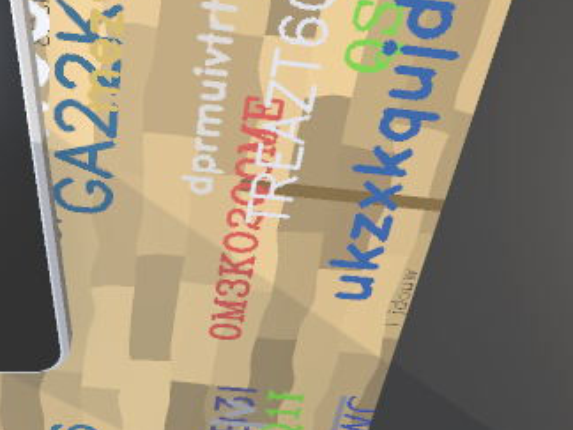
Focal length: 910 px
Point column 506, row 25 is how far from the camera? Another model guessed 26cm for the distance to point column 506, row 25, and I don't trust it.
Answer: 20cm, roughly.
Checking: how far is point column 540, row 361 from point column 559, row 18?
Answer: My estimate is 11cm.
